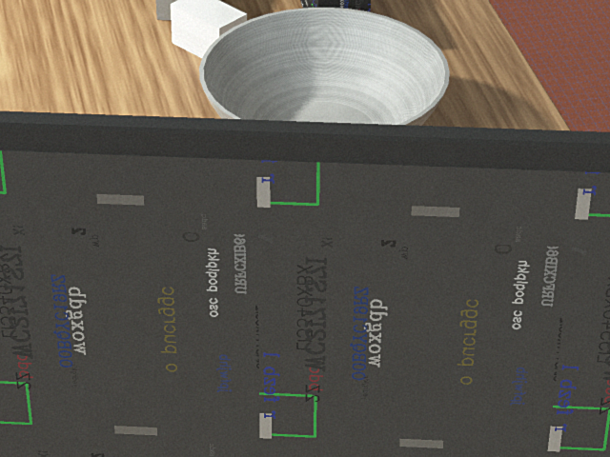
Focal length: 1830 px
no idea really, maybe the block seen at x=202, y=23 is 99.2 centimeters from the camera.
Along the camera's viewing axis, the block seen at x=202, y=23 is 135.8 centimeters out.
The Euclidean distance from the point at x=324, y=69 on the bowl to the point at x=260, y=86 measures 5.1 centimeters.
